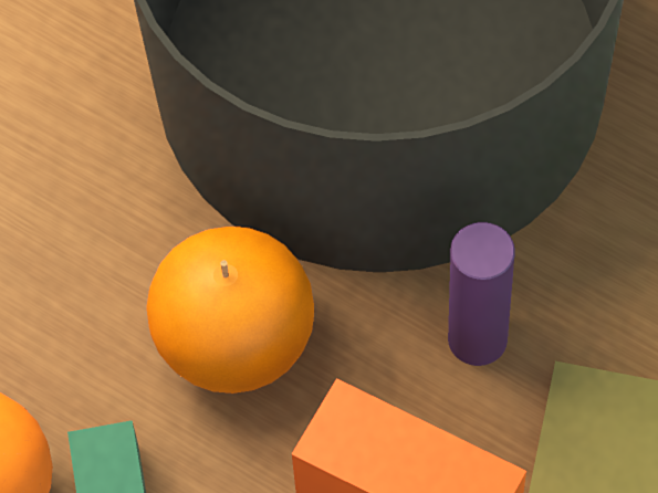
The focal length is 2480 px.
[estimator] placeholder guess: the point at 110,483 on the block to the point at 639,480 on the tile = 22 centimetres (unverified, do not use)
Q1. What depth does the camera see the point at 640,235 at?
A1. About 103 centimetres

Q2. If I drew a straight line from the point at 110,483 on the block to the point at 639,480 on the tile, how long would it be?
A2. About 21 centimetres

